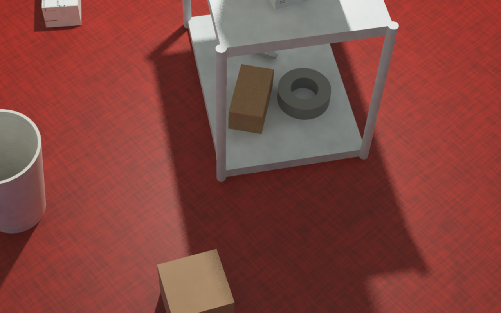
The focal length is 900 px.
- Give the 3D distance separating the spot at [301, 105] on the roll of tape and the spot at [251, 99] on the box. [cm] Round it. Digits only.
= 6
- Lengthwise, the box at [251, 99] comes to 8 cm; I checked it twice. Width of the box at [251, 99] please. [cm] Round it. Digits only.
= 4
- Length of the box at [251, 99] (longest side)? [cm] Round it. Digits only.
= 8
